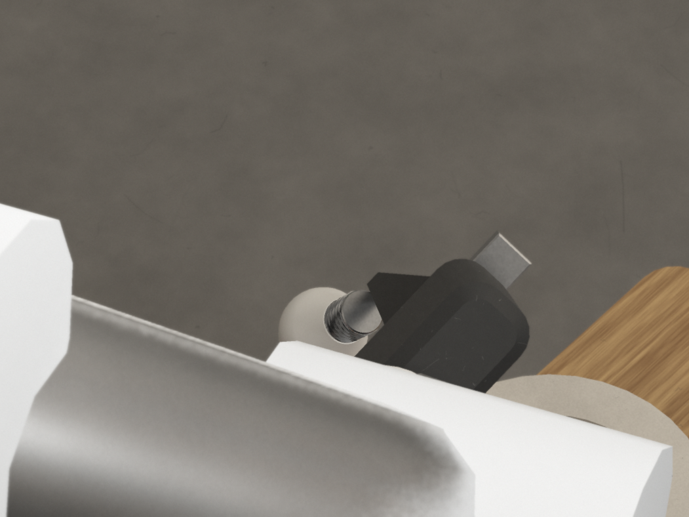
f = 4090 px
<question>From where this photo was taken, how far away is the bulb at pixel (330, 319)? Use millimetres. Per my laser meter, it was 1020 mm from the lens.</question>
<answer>1020 mm</answer>
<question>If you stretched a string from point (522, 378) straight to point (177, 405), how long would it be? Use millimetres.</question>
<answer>584 mm</answer>
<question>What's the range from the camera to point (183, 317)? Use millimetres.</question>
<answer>2068 mm</answer>
